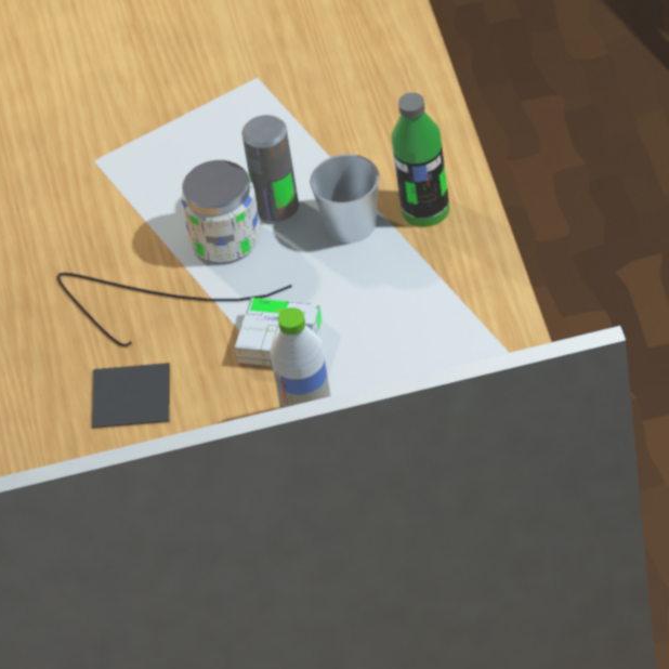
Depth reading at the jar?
539 cm
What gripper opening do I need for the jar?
8 cm
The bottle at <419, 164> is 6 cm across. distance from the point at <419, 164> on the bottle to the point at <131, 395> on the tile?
46 cm
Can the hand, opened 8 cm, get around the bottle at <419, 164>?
yep
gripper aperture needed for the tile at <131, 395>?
10 cm
